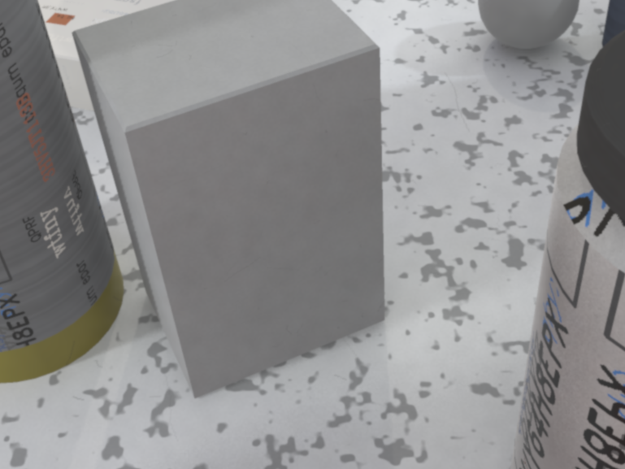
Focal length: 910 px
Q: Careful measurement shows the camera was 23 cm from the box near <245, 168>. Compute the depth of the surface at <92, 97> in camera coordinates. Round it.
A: 25 cm.
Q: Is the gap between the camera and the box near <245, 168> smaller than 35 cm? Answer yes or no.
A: Yes.
